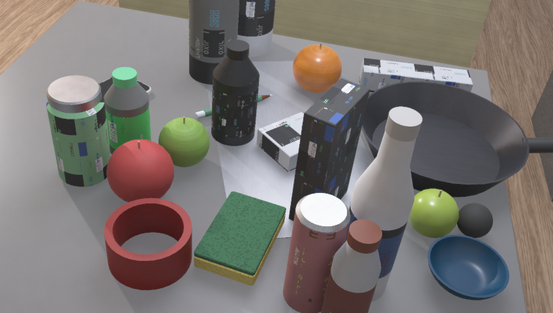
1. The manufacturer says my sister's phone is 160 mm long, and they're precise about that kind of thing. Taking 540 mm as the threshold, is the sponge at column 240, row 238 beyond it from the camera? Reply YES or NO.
YES
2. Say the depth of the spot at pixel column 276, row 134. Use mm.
836 mm
